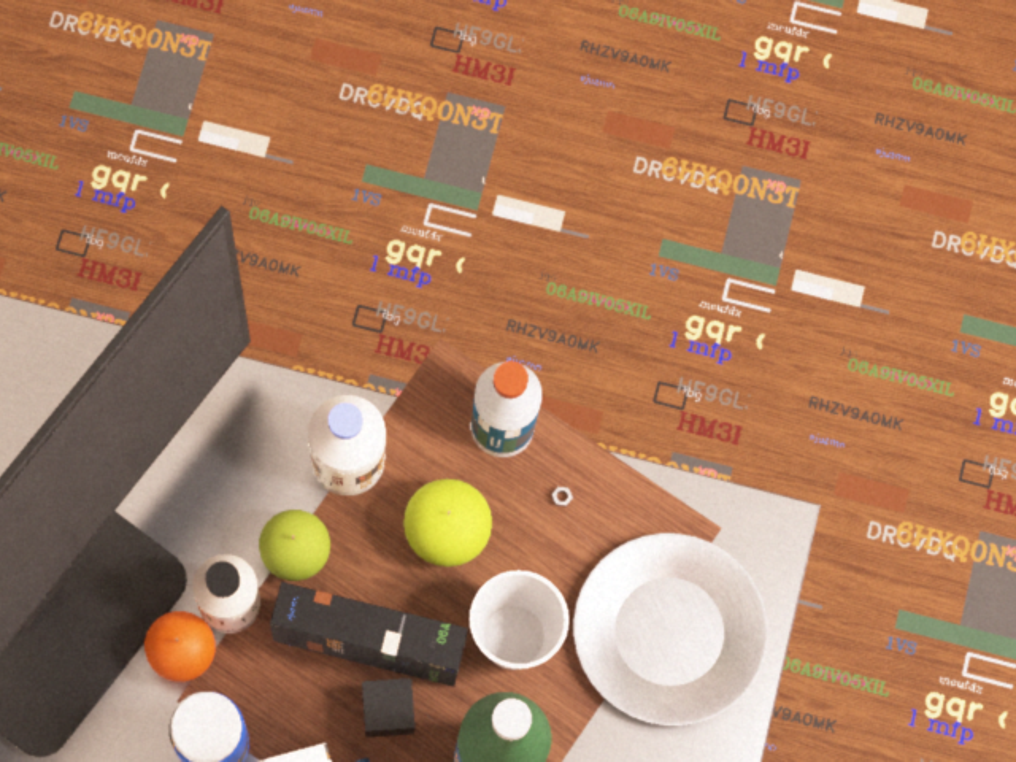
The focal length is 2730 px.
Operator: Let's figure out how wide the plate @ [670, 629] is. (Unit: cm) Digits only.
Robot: 17
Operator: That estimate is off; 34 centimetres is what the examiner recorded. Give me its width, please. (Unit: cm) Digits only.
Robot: 34
